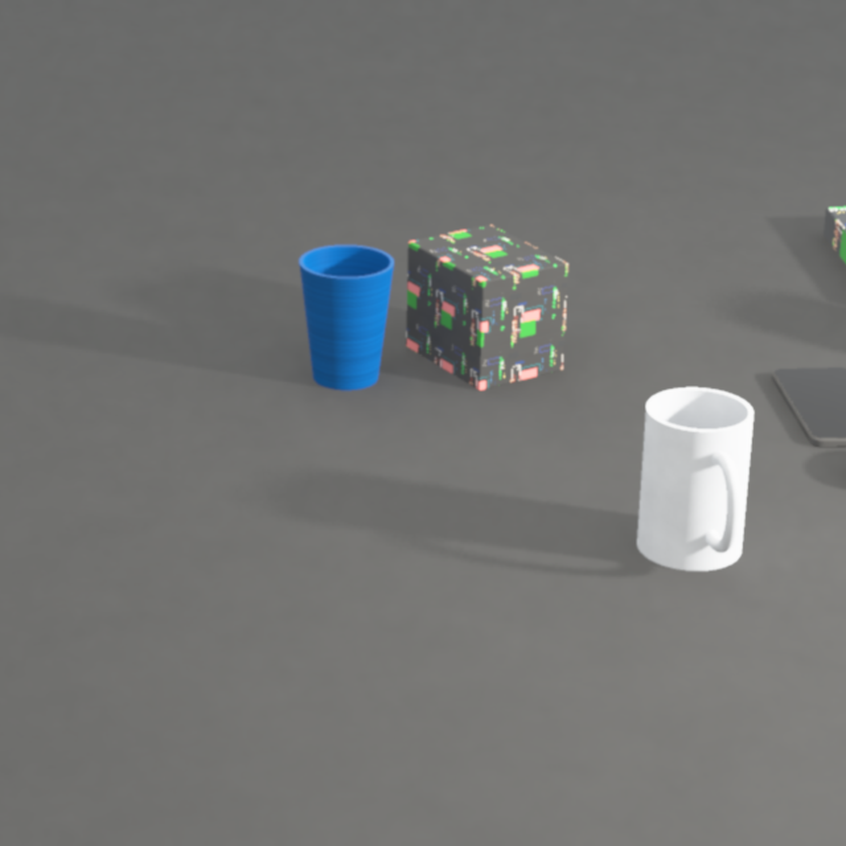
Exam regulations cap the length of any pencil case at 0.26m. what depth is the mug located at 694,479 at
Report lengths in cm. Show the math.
True span: about 13.3 cm
Endpoints: (686, 568), (701, 389)
Apparent span = sqrt((701 - 686)^2 + (568 - 389)^2) = 180 px
Focal length: about 2350 px
Depth = focal length * true span / apparent span = 2350 * 13.3 / 180 = 173.6 cm
